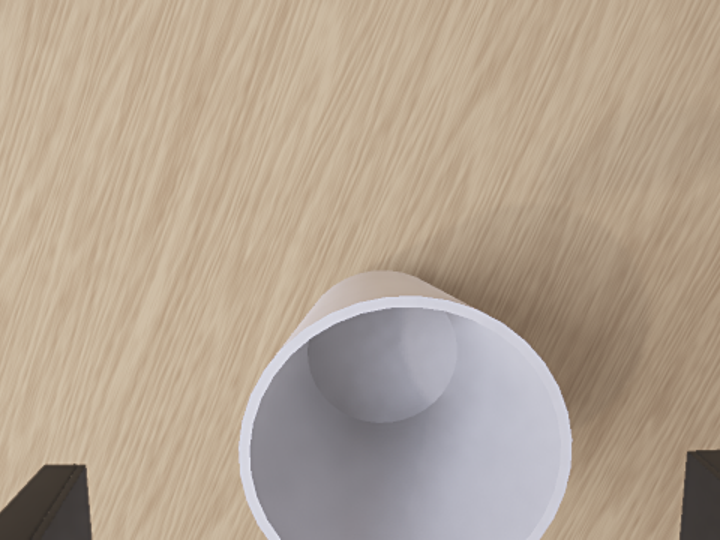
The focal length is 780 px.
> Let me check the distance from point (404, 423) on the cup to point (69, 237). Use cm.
Approximately 14.8 cm.
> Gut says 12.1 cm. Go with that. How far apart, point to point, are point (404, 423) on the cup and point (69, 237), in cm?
Roughly 14.8 cm.
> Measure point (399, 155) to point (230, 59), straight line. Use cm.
Approximately 7.1 cm.
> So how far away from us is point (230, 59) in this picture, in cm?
Its depth is about 28.1 cm.
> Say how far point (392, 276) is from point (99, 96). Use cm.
Just about 12.6 cm.
